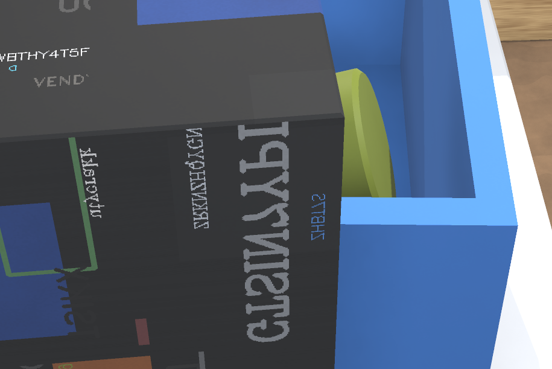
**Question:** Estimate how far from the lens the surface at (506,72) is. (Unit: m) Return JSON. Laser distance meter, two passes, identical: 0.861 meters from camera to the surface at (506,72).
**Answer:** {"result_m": 0.861}

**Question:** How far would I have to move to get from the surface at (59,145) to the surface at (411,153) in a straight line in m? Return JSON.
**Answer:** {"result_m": 0.472}

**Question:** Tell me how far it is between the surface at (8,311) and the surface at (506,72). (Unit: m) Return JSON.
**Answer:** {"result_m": 0.565}

